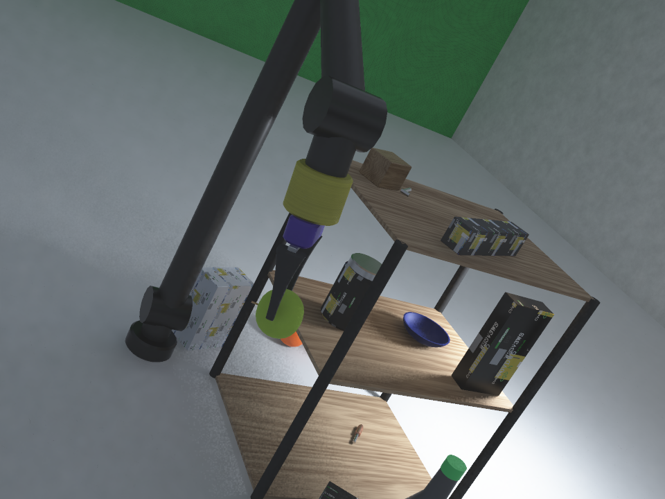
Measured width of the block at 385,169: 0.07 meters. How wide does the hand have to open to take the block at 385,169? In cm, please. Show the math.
Physical size ~ 7.0 cm (your figure)
There's nothing to calculate: the width is 7.0 cm.
